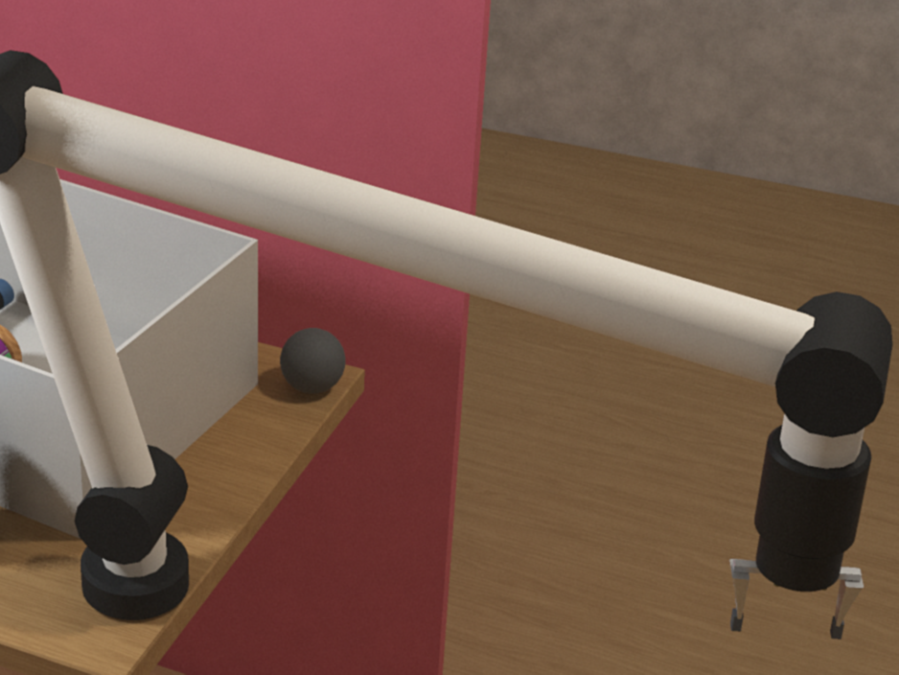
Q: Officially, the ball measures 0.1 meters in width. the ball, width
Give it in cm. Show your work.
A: True size = 10.0 cm, as given
There's nothing to calculate: the width is 10.0 cm.
